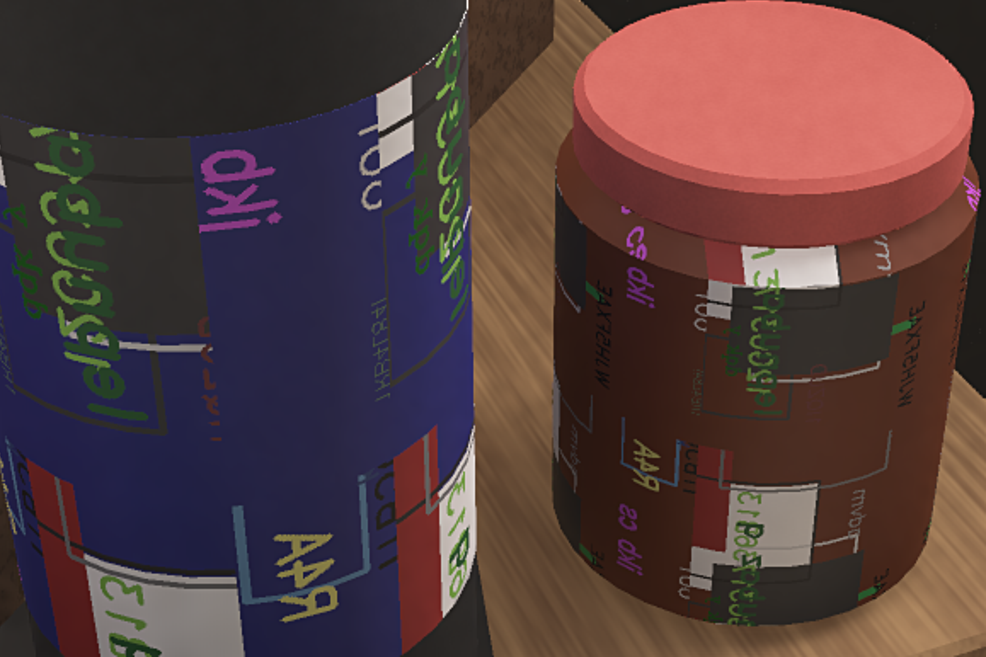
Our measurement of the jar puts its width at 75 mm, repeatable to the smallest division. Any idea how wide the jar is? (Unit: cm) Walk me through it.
True size = 7.5 cm (as stated)
So the width is 7.5 cm.
